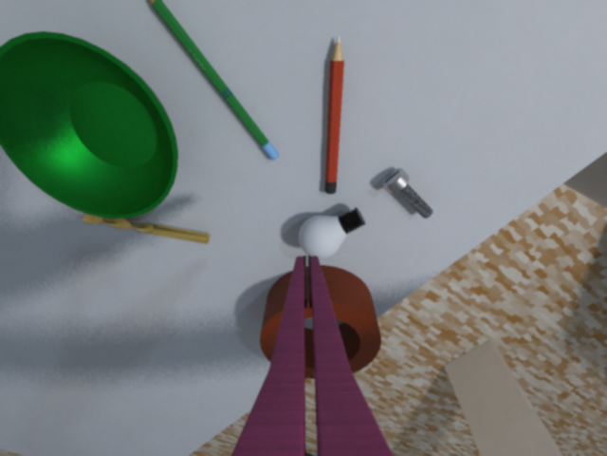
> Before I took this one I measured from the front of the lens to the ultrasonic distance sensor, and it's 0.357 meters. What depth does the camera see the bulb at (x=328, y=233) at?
0.231 meters.
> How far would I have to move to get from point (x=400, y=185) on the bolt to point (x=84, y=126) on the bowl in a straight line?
0.239 meters.
